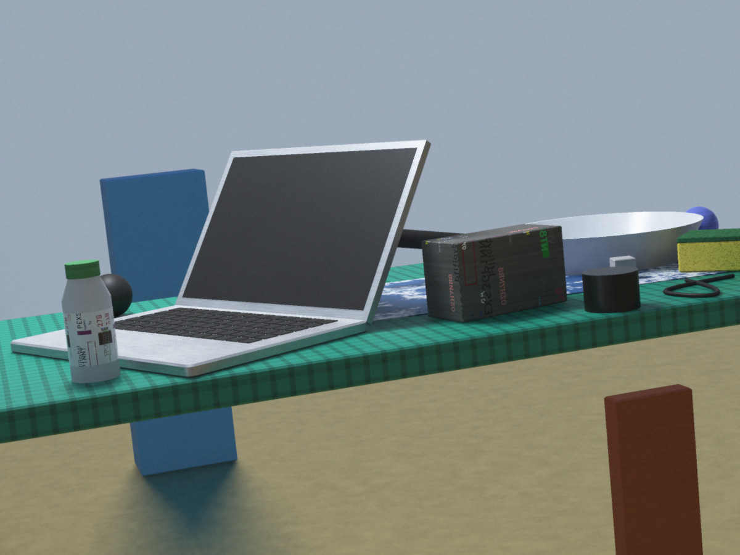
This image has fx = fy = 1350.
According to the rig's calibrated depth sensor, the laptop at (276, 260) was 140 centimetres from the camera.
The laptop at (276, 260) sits 140 centimetres from the camera.
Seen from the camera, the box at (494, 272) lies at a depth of 127.8 centimetres.
